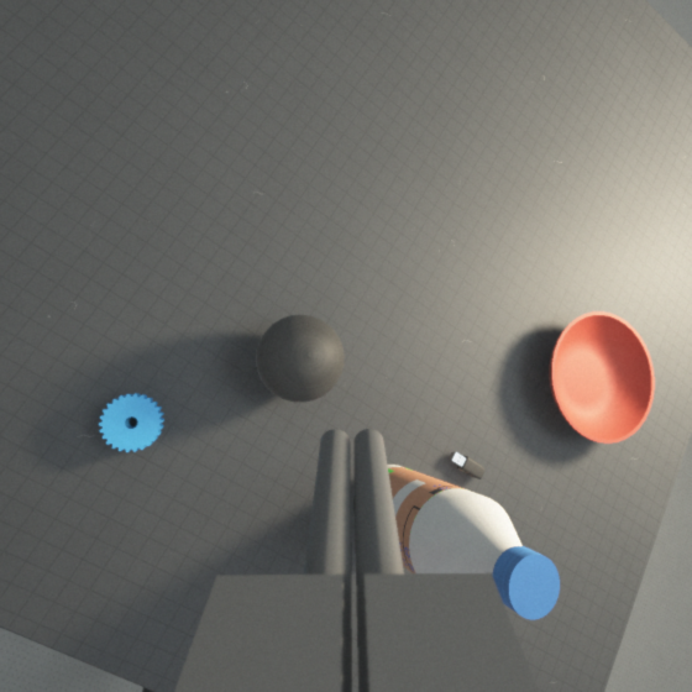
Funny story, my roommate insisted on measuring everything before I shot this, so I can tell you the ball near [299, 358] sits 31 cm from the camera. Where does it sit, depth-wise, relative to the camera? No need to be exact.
That's given as 31 cm.

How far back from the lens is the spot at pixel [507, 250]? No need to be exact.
The camera is 45 cm from the spot at pixel [507, 250].

